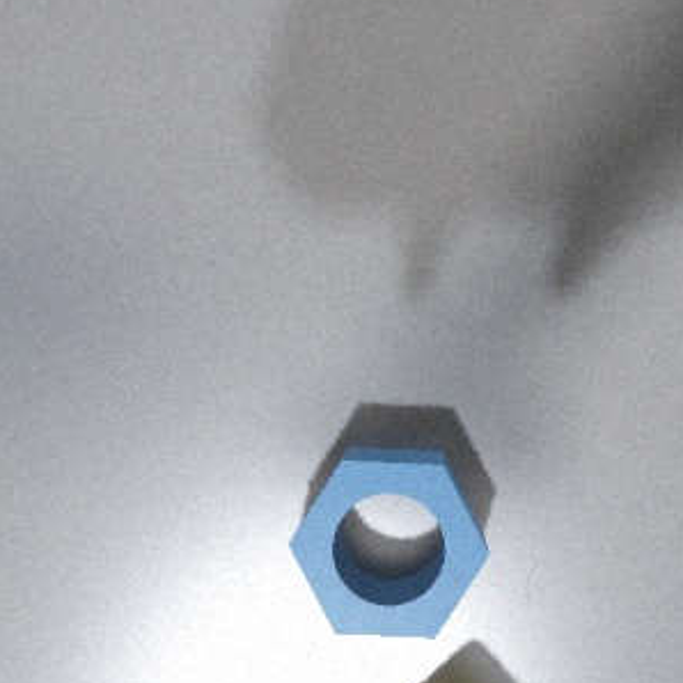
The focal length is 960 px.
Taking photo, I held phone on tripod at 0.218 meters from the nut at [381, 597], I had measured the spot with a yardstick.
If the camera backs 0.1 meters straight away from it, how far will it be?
0.318 meters
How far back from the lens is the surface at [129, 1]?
0.233 meters
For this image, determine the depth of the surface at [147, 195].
0.234 meters
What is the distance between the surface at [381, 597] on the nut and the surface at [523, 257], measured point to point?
0.085 meters
